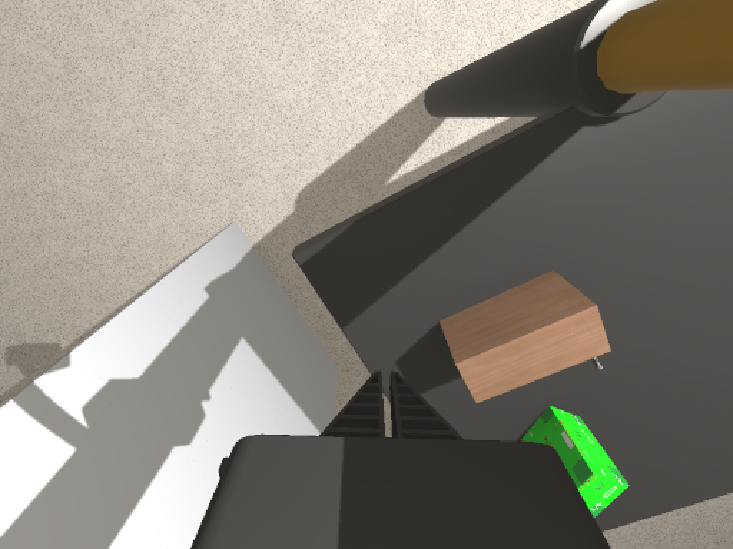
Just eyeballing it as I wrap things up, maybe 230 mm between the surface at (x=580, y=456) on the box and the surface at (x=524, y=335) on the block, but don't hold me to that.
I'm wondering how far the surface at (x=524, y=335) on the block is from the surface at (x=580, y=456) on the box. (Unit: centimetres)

Roughly 17.5 centimeters

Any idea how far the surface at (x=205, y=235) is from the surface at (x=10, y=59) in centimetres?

Roughly 60.9 centimeters

